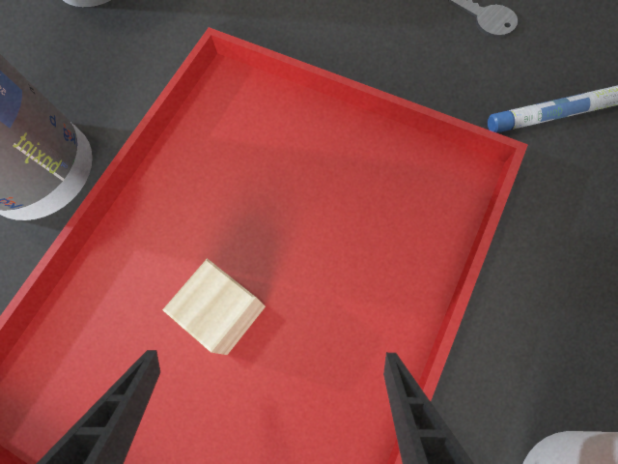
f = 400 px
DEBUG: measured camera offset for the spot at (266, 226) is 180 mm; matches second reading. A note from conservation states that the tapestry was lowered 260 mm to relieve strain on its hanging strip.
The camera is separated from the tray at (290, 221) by 180 mm.
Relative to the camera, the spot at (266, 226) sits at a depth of 180 mm.
